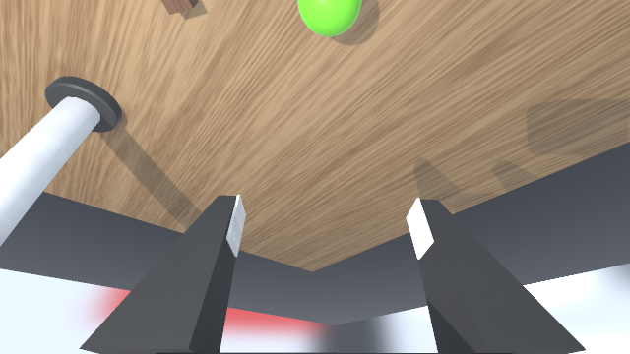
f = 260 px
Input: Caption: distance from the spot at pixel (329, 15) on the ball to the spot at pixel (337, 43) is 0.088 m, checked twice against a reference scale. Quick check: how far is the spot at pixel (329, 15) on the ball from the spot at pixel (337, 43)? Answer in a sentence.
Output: Measured point to point, the spot at pixel (329, 15) on the ball and the spot at pixel (337, 43) are 0.088 m apart.
